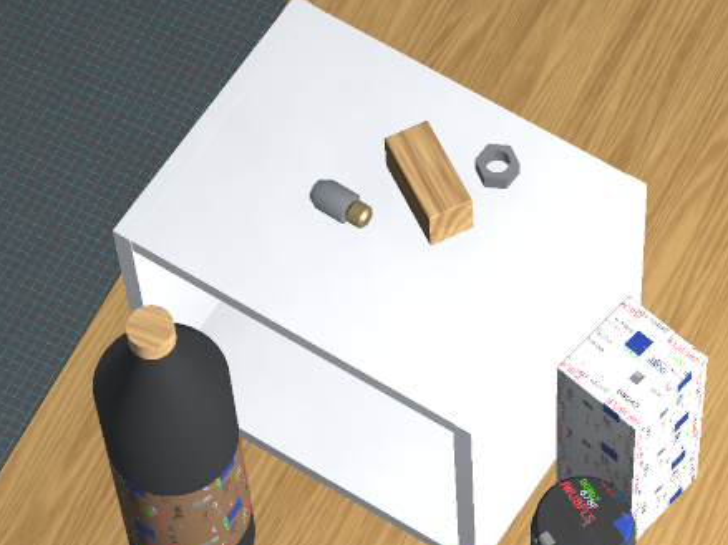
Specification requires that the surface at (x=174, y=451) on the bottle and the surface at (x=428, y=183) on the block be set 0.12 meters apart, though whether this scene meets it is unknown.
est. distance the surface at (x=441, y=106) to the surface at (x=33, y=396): 0.94 meters
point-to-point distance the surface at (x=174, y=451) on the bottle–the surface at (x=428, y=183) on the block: 0.24 meters
